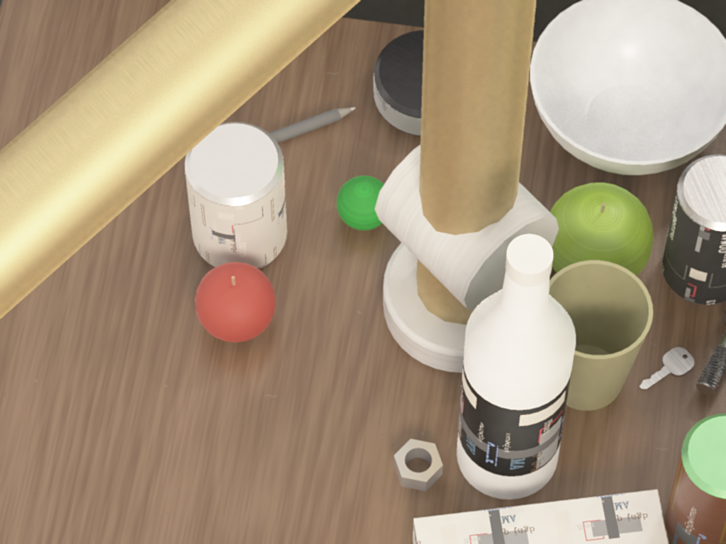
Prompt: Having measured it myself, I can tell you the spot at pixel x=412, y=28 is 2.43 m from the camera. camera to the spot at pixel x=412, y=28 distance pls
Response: 2.43 m.

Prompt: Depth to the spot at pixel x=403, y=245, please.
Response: 2.27 m.

